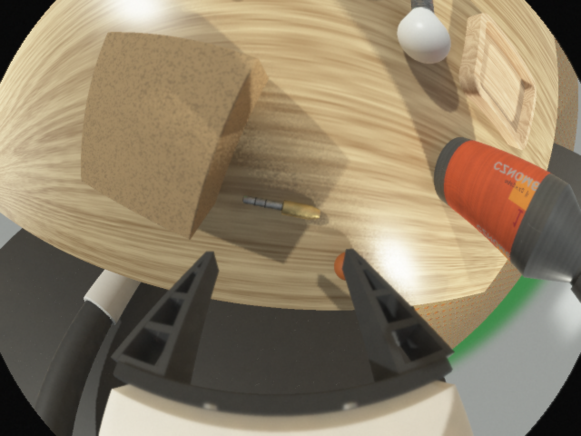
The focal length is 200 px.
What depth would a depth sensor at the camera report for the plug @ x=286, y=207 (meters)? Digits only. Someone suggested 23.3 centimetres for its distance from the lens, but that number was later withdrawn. 0.141
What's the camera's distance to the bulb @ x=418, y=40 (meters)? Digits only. 0.066
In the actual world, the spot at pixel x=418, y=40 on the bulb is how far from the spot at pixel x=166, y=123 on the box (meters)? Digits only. 0.147
